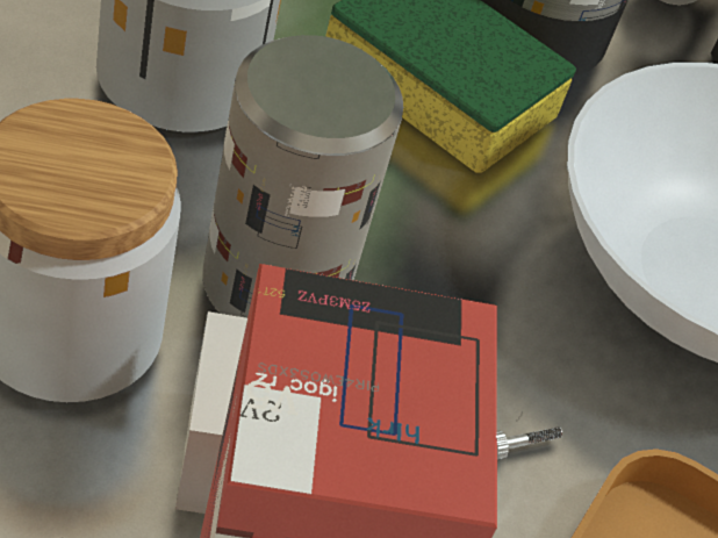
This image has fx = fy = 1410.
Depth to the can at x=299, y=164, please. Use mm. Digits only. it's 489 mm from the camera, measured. 489
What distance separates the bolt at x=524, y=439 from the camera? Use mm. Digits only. 549
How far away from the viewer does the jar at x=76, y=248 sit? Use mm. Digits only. 461
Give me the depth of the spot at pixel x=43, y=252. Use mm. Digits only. 464
